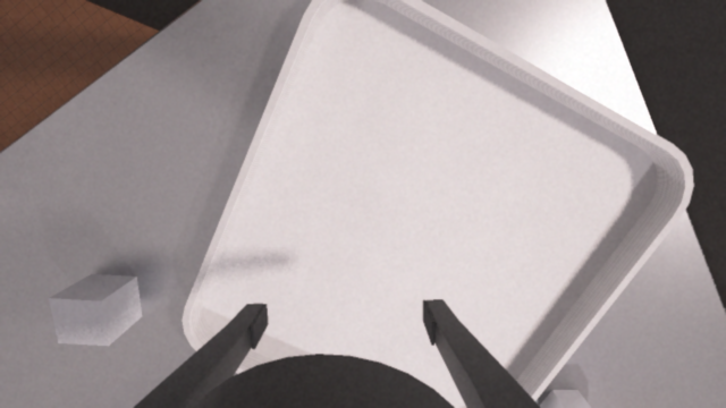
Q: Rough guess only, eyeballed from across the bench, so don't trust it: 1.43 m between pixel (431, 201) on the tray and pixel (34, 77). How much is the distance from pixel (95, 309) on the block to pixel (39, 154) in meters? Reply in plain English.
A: A string stretched from pixel (95, 309) on the block to pixel (39, 154) would measure 0.124 m.
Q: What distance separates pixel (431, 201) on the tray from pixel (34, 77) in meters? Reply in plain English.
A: The vector from pixel (431, 201) on the tray to pixel (34, 77) has a length of 1.284 m.
